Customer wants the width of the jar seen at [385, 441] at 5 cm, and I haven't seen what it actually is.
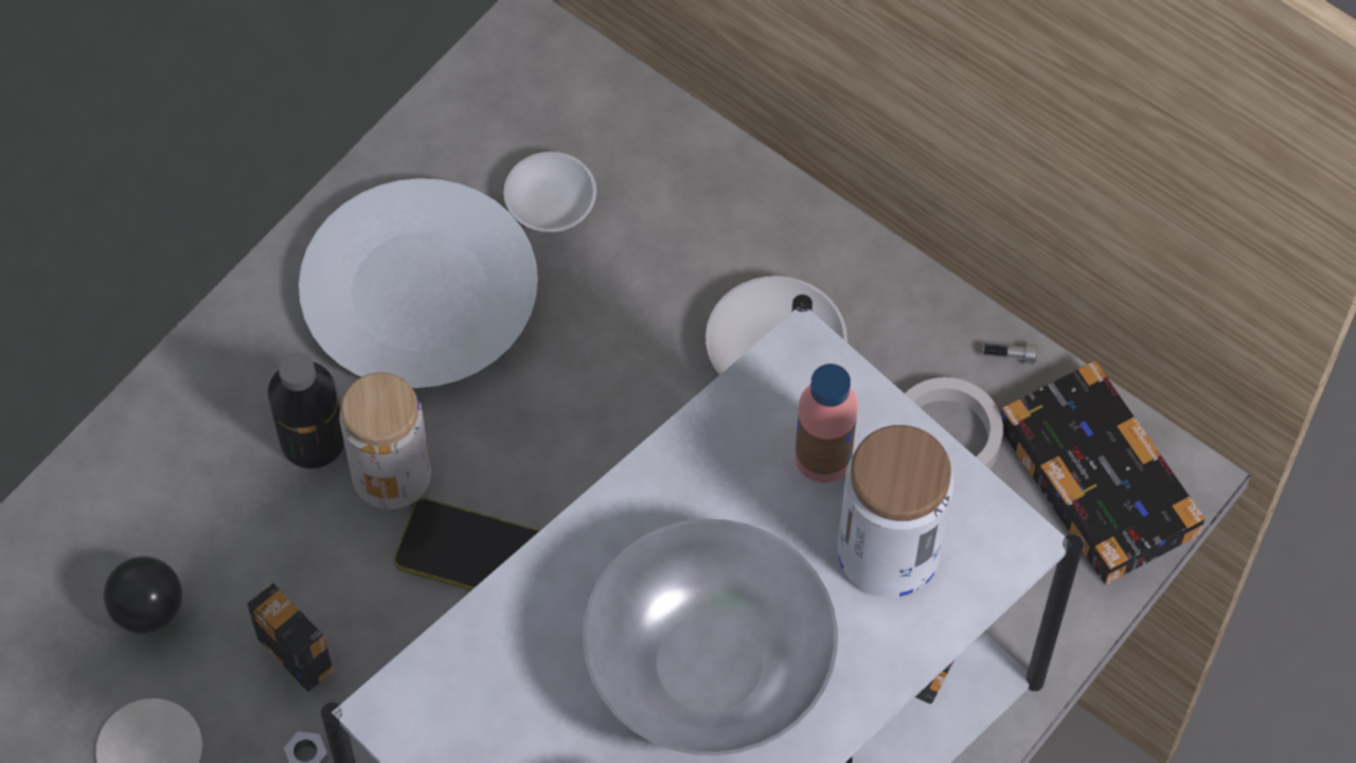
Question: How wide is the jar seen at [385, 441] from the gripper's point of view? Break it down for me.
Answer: Distance from the camera: about 267.4 cm
Edge pixels: (345, 448), (425, 432)
Apparent size = sqrt((425 - 345)^2 + (448 - 432)^2) = 82 px
Focal length: about 3160 px
Physical size = distance from the camera * apparent size / focal length = 267.4 * 82 / 3160 = 6.9 cm
